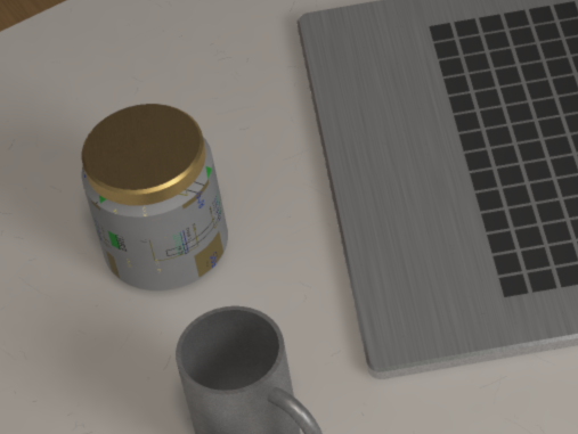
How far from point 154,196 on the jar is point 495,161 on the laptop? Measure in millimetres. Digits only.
252
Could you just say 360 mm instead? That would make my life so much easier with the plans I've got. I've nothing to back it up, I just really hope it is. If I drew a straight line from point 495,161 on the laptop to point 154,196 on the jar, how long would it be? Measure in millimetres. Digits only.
252
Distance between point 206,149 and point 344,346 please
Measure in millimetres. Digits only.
159
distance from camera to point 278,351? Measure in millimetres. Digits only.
1051
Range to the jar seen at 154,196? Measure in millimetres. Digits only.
1138
